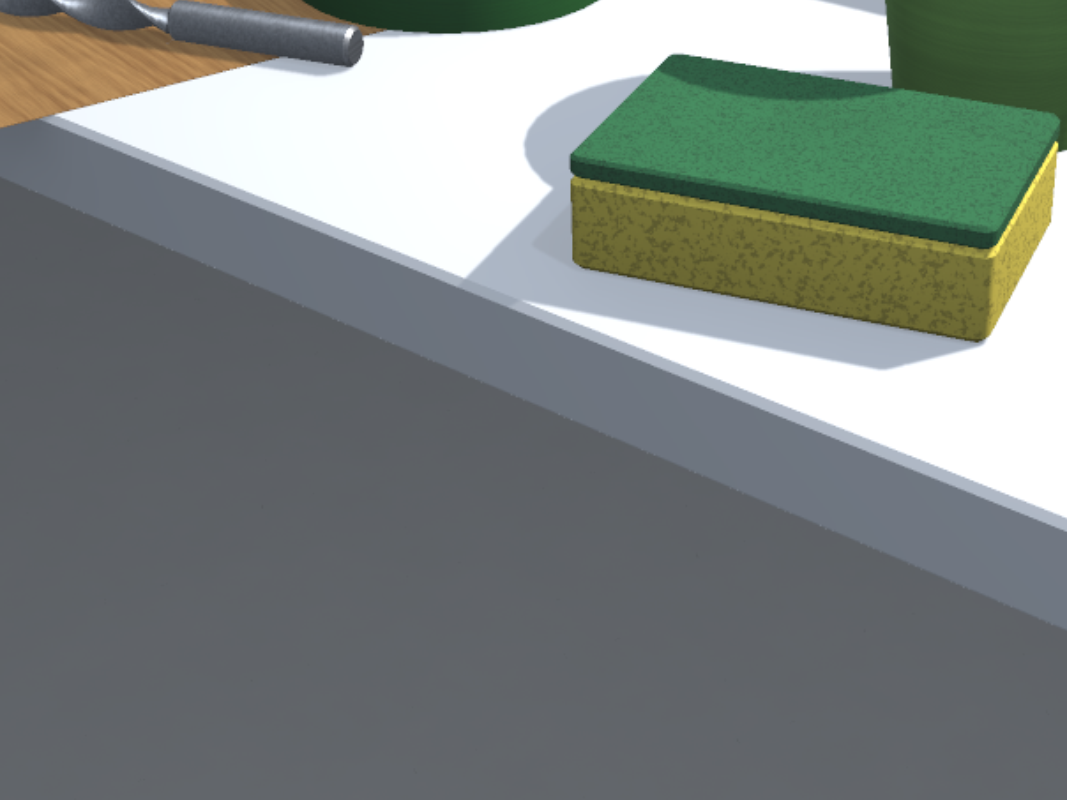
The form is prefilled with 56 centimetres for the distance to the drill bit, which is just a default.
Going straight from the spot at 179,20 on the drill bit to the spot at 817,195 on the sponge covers 25.2 centimetres.
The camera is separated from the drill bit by 70.6 centimetres.
